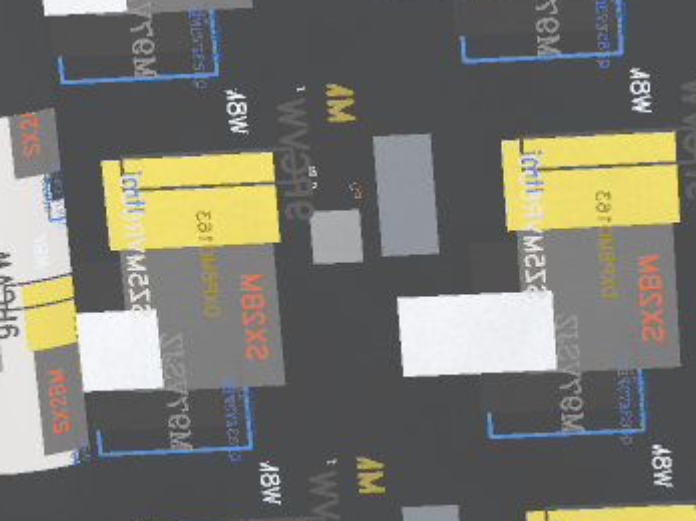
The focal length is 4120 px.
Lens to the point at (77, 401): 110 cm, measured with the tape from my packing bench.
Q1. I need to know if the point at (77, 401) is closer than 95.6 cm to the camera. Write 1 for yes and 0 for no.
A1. 0

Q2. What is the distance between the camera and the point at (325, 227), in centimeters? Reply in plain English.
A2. It's 86.3 cm away.

